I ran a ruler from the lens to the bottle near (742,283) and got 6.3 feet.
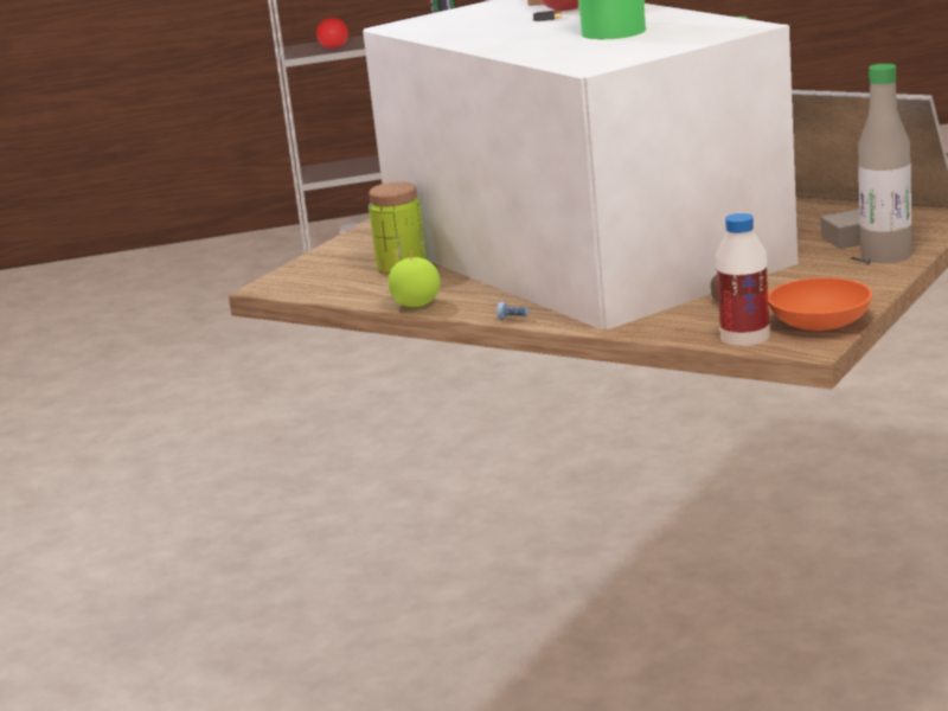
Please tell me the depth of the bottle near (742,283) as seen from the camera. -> 6.3 feet
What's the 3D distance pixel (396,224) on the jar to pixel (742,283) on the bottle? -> 1.7 feet
